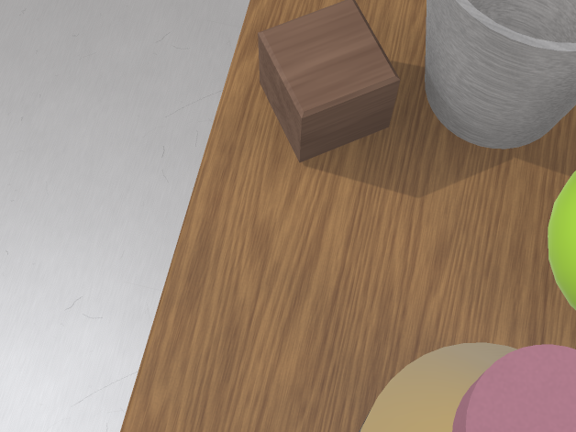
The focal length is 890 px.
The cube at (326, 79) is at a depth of 32.6 cm.
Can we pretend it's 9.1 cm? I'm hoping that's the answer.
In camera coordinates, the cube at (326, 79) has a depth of 32.6 cm.
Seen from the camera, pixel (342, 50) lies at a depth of 33.1 cm.
